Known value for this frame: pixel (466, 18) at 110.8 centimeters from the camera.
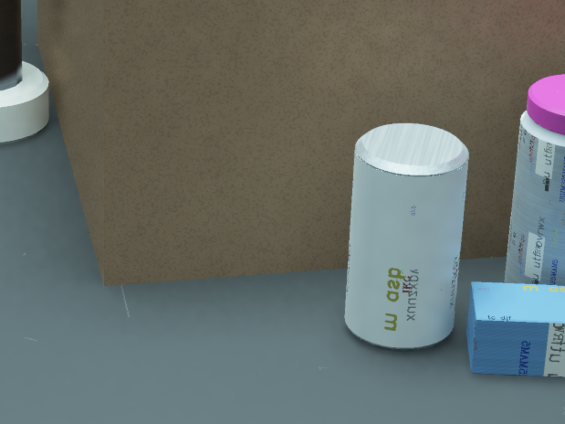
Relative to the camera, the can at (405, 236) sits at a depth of 104.5 centimeters.
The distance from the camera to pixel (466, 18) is 110.8 centimeters.
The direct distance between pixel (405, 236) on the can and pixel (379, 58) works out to 12 centimeters.
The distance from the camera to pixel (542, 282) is 109.8 centimeters.
